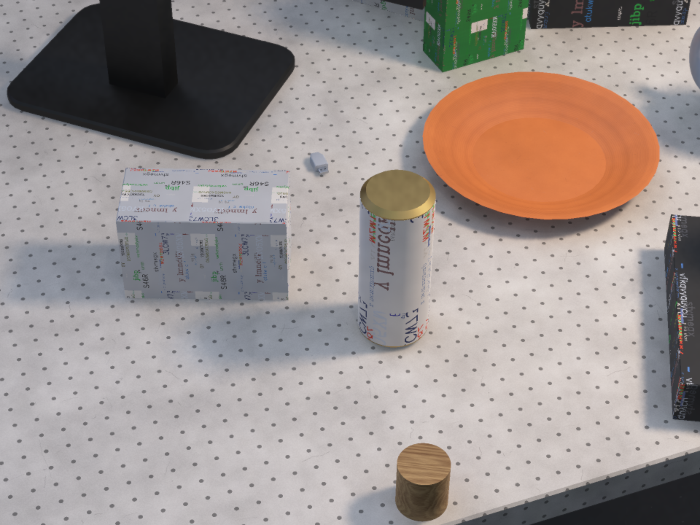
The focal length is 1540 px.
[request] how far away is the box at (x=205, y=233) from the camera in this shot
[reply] 1139 mm
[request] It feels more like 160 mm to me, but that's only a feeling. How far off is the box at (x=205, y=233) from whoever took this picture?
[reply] 1139 mm
